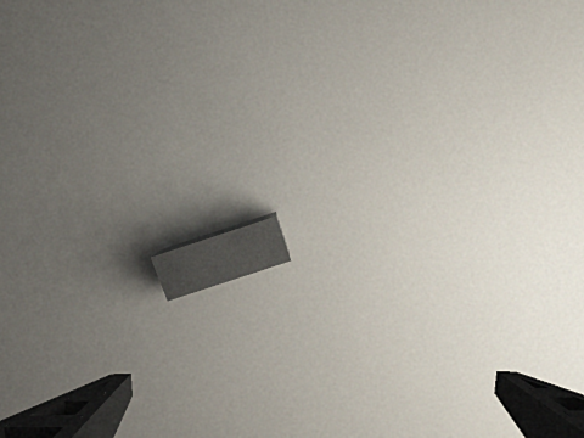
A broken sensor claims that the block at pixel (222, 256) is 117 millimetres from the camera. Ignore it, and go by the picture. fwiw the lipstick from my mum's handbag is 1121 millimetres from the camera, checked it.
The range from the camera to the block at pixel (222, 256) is 201 millimetres.
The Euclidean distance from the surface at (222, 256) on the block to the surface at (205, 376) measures 80 millimetres.
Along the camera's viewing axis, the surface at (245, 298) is 224 millimetres out.
